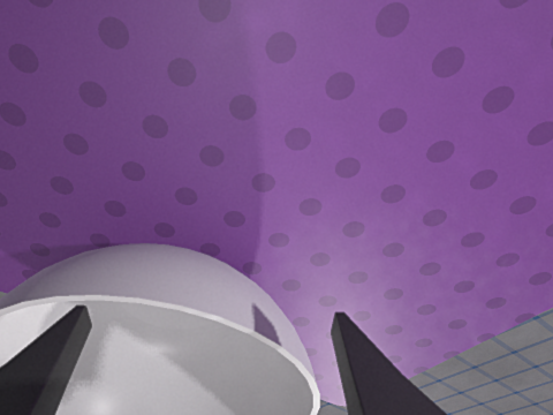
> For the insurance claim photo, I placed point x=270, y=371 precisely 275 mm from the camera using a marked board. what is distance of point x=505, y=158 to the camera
205 mm from the camera.
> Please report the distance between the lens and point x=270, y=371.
That's given as 275 mm.
